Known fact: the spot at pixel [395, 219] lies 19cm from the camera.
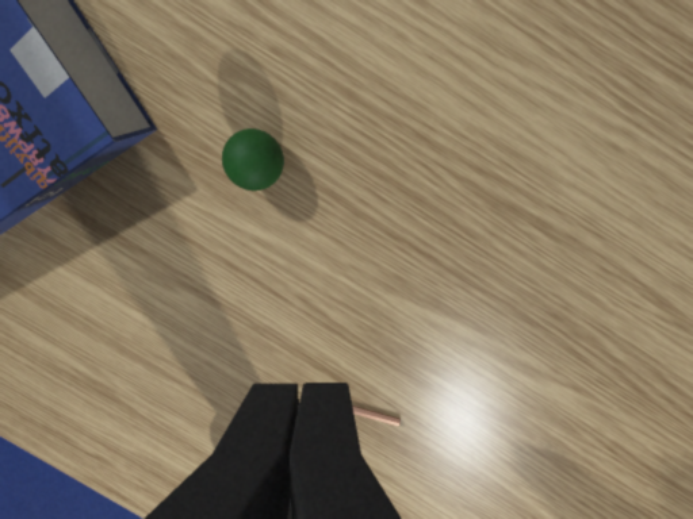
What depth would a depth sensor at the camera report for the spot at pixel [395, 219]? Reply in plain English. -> The camera is 19cm from the spot at pixel [395, 219].
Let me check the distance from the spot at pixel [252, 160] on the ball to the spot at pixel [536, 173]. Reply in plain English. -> I get 11.2cm.
